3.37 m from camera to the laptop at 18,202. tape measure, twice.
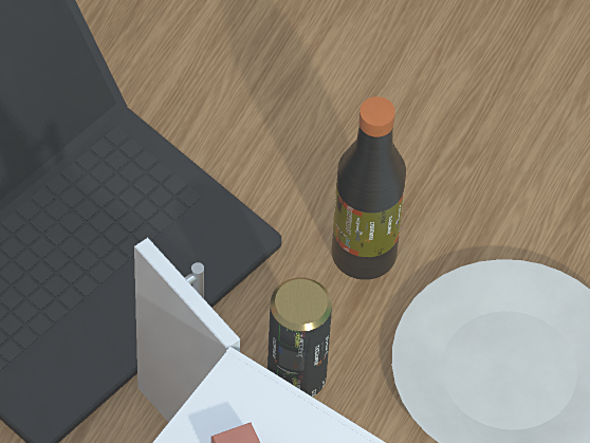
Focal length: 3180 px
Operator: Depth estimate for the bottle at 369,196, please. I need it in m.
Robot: 3.21 m
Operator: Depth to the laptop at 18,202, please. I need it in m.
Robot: 3.37 m
